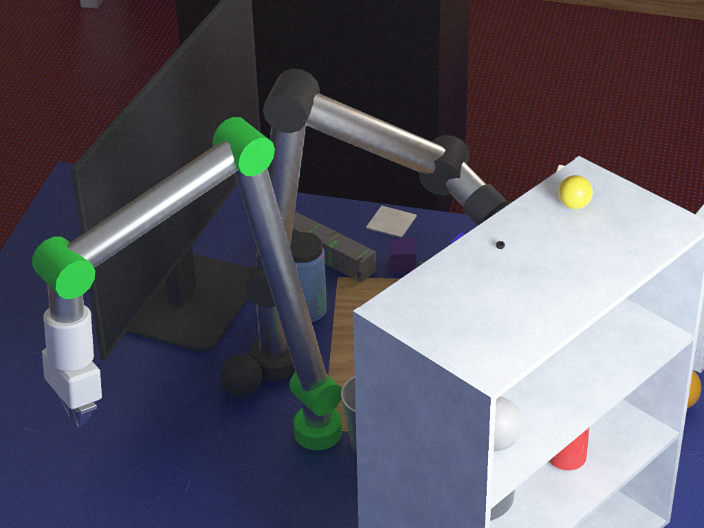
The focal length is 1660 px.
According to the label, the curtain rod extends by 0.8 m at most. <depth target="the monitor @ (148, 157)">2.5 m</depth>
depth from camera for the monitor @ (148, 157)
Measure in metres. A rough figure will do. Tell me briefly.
You said it's 2.5 m.

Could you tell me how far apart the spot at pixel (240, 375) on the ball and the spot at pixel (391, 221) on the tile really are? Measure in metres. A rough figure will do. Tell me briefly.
I get 0.5 m.

